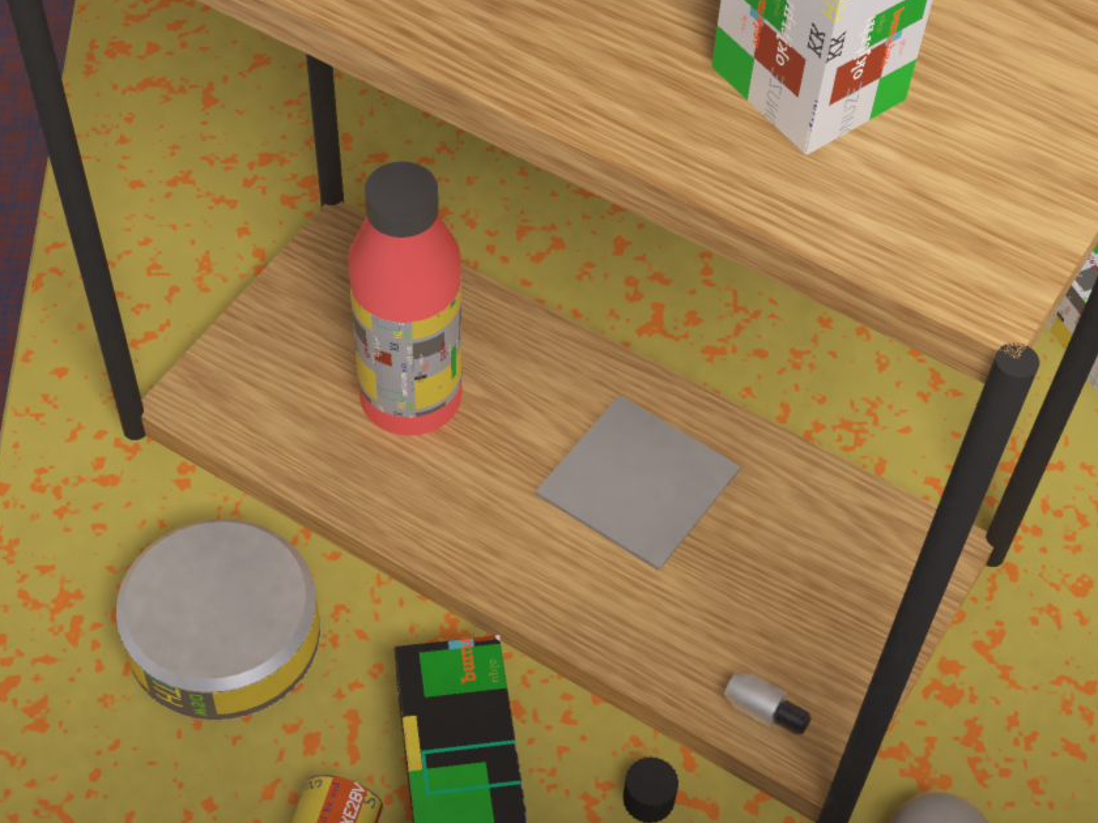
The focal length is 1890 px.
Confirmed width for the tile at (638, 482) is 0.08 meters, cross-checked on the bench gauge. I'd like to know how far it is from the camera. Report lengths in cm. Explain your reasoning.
Physical span = 8.0 cm (from the question)
Edge pixels: (578, 443), (700, 519)
Span in pixels = sqrt((700 - 578)^2 + (519 - 443)^2) = 144 px
Distance from the camera = focal length * physical span / span in pixels = 1890 * 8.0 / 144 = 105.0 cm
